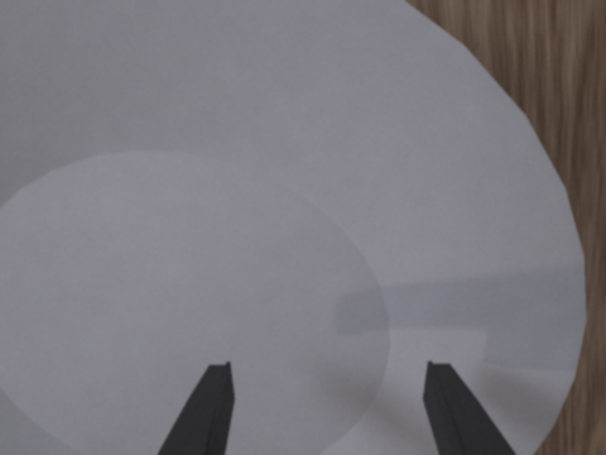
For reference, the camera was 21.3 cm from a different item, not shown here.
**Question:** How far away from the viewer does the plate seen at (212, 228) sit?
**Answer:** 13.8 cm

